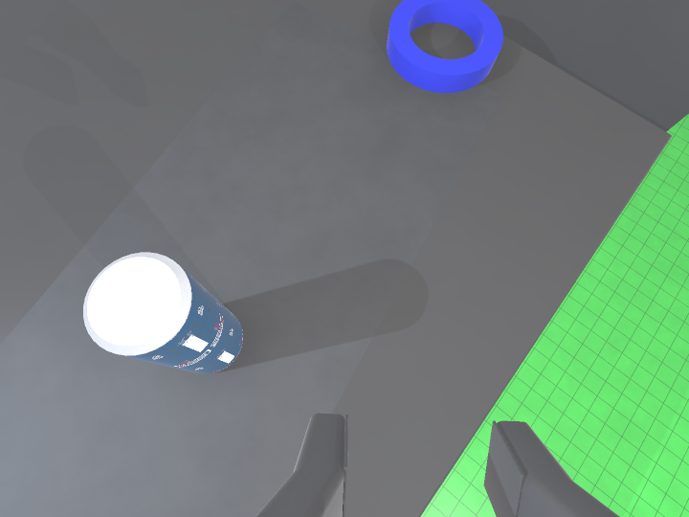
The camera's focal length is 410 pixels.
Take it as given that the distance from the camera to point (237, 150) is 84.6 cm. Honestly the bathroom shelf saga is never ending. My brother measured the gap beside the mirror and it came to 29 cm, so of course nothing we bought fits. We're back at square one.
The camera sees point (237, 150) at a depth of 84.6 cm.
